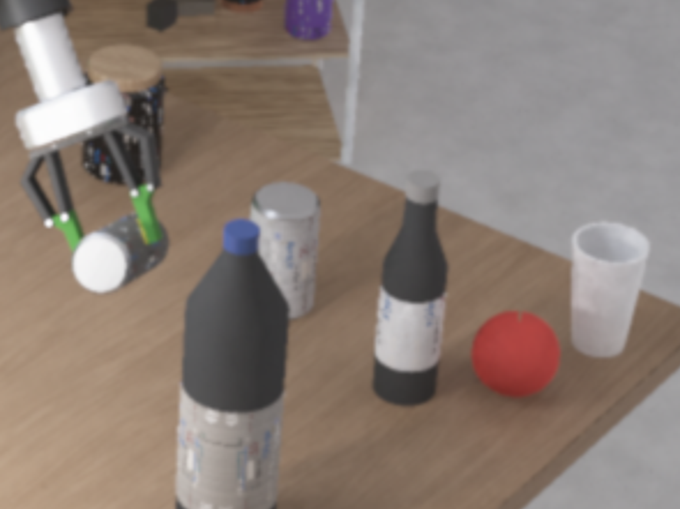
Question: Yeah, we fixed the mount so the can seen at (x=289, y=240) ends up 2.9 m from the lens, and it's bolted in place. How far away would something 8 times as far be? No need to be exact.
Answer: 23.2 m

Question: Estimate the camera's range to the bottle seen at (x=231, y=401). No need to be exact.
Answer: approximately 2.6 m

